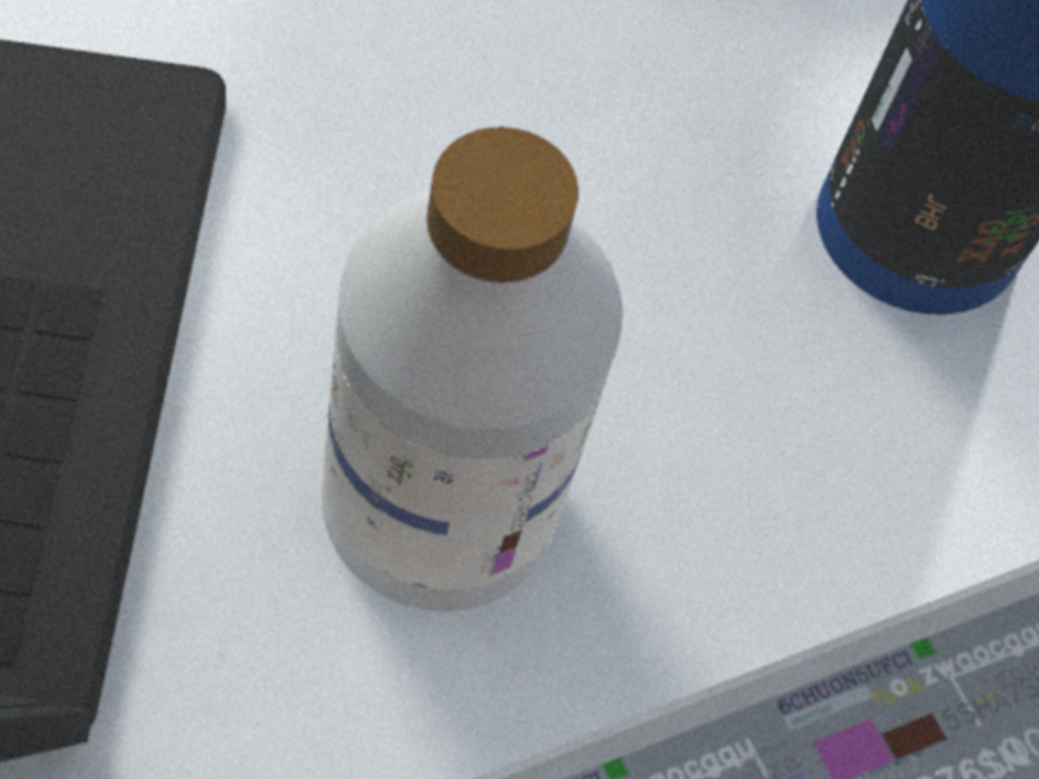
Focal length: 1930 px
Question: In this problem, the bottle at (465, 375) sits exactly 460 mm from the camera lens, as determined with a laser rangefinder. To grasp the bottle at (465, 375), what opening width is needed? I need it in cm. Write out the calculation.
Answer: Distance = 46.0 cm (given)
Opposite edges: (336, 324), (595, 410)
Apparent size = sqrt((595 - 336)**2 + (410 - 324)**2) = 273 px
Actual size = distance * apparent size / focal length = 46.0 * 273 / 1930 = 6.5 cm
